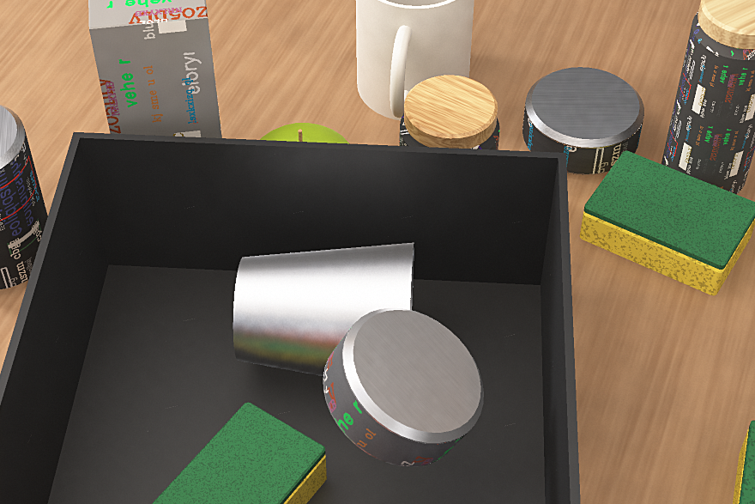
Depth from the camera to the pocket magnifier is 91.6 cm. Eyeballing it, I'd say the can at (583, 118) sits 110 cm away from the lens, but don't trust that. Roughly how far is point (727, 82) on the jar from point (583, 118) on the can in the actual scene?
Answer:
roughly 12.2 cm
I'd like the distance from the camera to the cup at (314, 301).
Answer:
roughly 79.2 cm
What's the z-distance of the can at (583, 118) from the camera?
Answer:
roughly 96.2 cm
